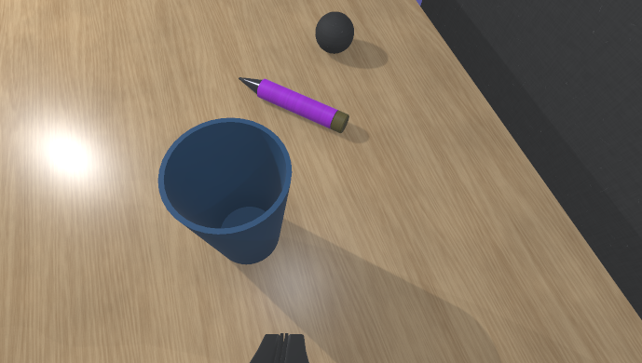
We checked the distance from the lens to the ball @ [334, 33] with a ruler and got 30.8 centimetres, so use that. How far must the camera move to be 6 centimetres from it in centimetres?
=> 24.8
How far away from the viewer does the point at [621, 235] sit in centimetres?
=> 54.4
